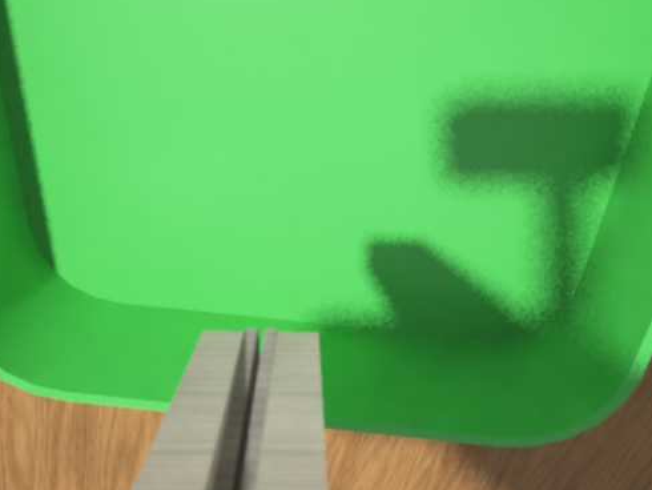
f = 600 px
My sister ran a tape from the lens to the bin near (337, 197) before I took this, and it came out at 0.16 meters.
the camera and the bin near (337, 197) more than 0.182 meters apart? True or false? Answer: False
